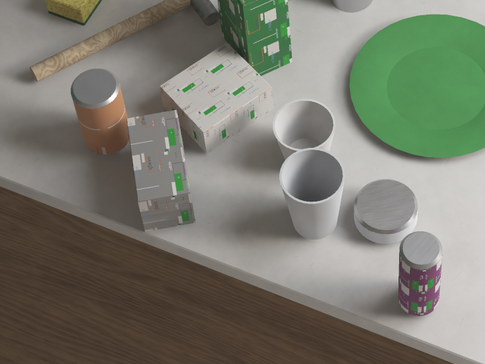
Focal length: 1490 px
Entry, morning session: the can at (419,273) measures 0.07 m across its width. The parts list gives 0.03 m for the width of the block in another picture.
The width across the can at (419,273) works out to 0.07 m.
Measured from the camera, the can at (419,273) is 2.48 m away.
